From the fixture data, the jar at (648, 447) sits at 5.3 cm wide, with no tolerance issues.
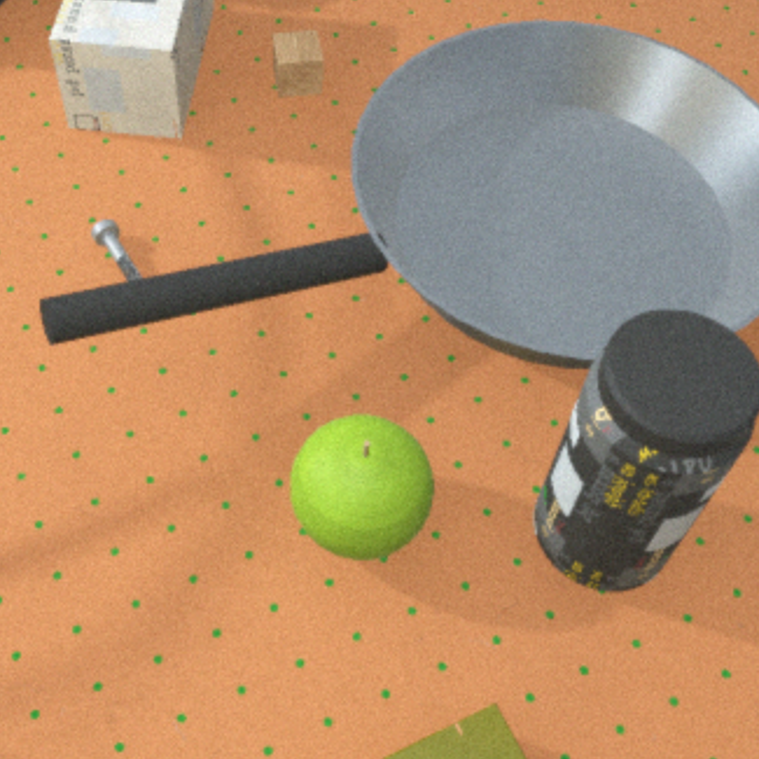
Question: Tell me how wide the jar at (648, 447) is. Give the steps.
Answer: Physical size ≈ 5.3 cm (from the question)
Answer: 5.3 cm
